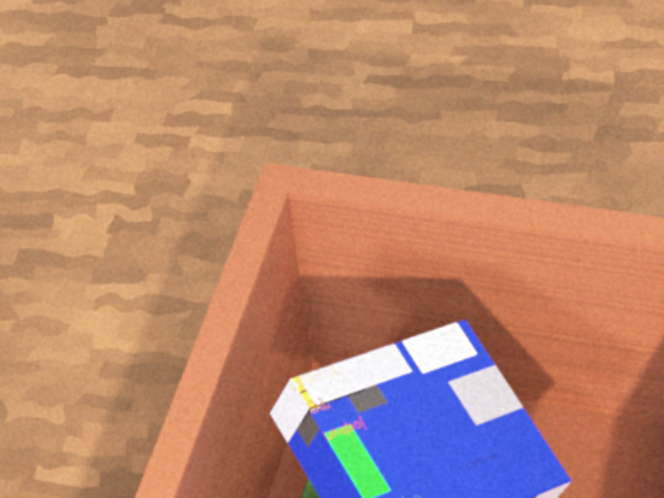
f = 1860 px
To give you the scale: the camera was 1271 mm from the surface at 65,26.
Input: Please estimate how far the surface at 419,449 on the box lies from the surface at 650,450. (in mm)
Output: about 206 mm
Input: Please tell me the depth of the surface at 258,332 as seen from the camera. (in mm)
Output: about 931 mm
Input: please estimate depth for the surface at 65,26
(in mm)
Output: 1271 mm
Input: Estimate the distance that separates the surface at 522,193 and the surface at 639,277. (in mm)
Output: about 217 mm
